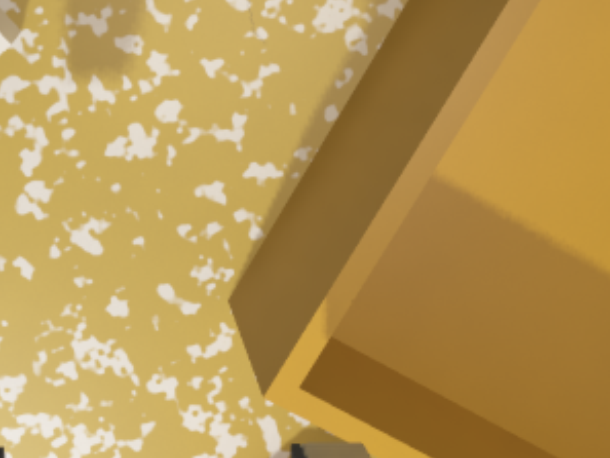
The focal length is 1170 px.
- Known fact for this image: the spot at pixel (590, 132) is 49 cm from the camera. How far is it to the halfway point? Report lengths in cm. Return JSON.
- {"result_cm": 24.5}
